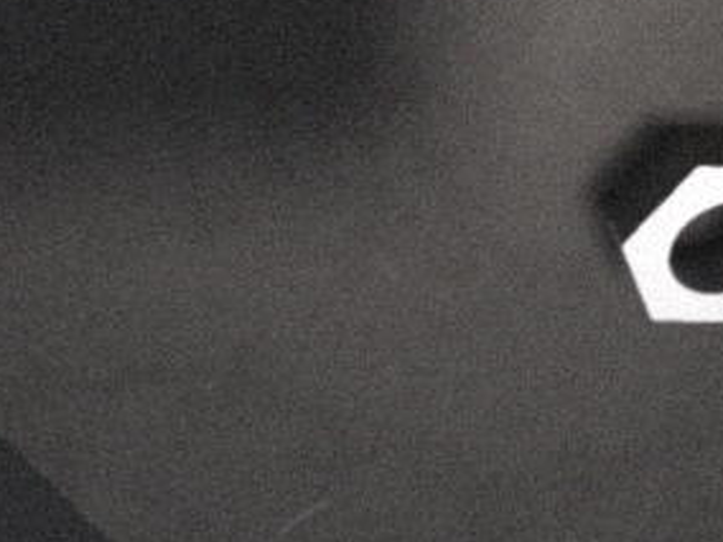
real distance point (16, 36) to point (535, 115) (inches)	4
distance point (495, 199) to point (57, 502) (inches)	40
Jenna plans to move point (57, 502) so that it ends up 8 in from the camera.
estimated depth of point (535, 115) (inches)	7
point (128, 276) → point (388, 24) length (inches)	3
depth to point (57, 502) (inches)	44
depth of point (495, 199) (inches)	8
